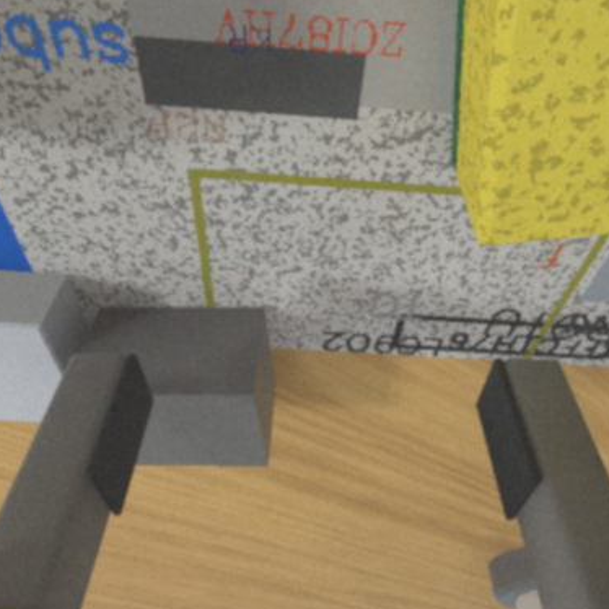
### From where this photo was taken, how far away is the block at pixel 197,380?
137 millimetres.

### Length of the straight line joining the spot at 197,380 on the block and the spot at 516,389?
81 millimetres.

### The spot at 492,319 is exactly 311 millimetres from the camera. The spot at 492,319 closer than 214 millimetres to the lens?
No.

